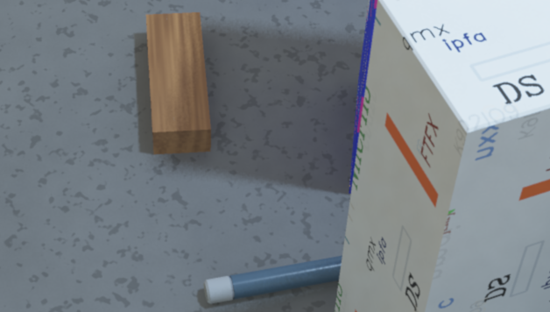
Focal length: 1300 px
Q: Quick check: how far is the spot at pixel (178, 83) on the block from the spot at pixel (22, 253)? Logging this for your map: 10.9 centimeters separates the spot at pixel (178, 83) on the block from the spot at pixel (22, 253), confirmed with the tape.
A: 10.9 centimeters
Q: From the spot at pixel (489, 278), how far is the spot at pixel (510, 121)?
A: About 8.4 centimeters
